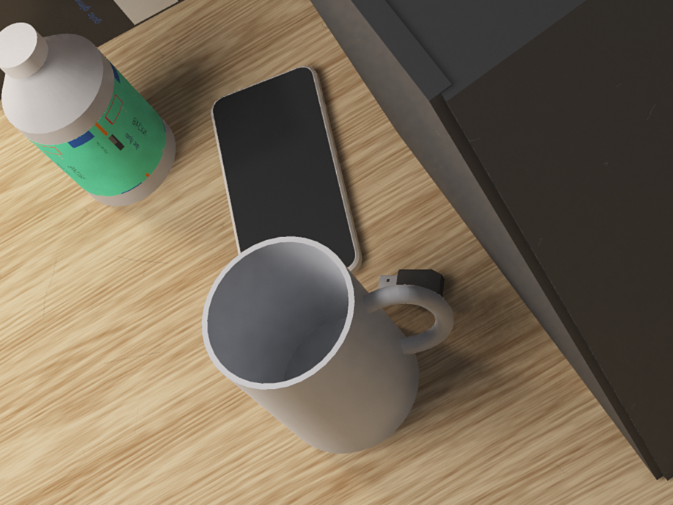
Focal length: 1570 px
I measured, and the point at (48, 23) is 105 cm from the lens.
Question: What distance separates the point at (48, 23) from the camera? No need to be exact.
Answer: 105 cm

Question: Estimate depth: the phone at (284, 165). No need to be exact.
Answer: 98 cm

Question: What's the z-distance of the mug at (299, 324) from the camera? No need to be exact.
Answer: 92 cm

